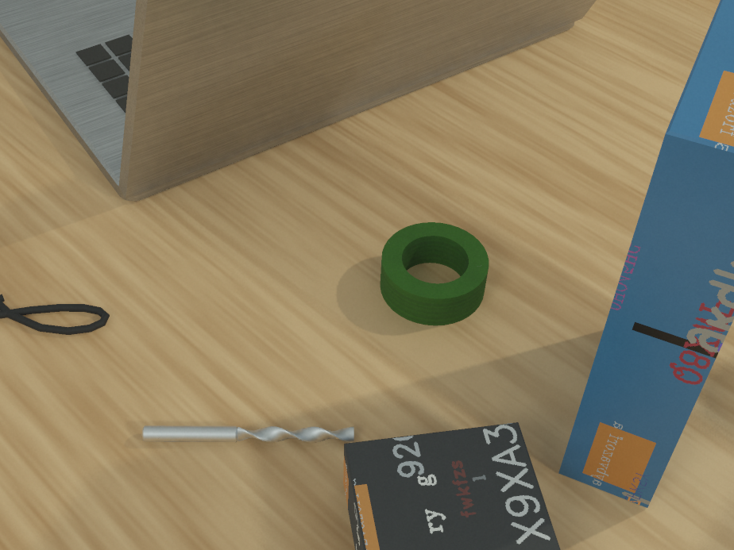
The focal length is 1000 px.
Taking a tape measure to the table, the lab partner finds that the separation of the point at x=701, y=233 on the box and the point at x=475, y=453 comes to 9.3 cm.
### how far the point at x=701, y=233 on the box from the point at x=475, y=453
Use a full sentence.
Taking depth into account, the point at x=701, y=233 on the box and the point at x=475, y=453 are 9.3 cm apart.

